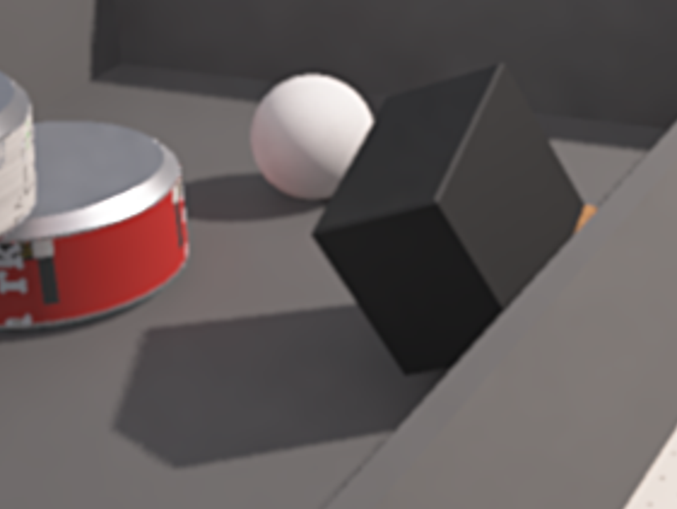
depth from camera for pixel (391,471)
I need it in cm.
~32.1 cm
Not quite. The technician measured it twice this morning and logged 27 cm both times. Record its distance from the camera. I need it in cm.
27 cm
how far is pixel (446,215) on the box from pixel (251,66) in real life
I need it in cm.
~23.8 cm
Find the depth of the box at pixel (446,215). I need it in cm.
~38.4 cm
